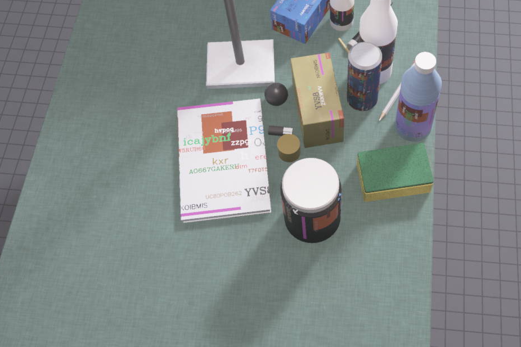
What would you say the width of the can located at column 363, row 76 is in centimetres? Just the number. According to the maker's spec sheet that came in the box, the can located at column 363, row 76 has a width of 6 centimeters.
6
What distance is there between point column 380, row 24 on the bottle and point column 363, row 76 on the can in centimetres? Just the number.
10
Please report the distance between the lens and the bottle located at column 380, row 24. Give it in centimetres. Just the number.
138.3
